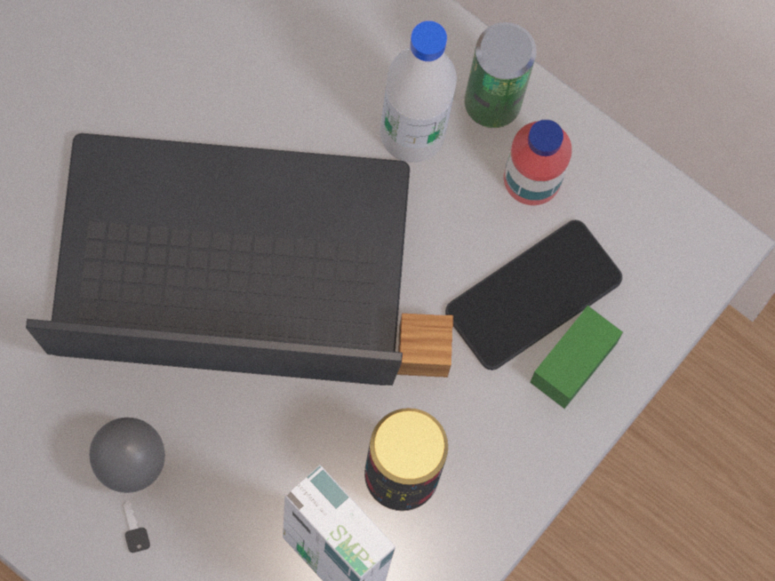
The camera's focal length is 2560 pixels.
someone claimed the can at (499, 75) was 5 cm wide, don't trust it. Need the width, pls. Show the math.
Distance ≈ 224.9 cm
Edges: (471, 67), (528, 83)
Span in pixels = sqrt((528 - 471)^2 + (83 - 67)^2) = 59 px
Actual span = distance * span in pixels / focal length = 224.9 * 59 / 2560 = 5.2 cm
